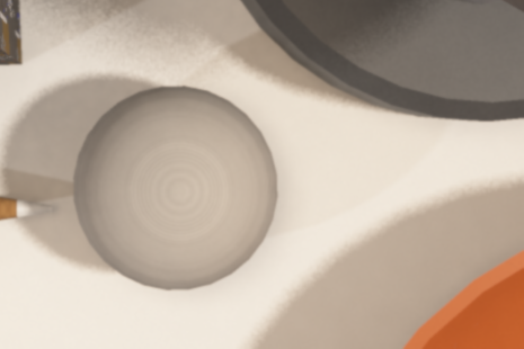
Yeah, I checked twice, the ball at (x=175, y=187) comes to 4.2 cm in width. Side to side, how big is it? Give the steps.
Physical span ≈ 4.2 cm (from the question)
Answer: 4.2 cm
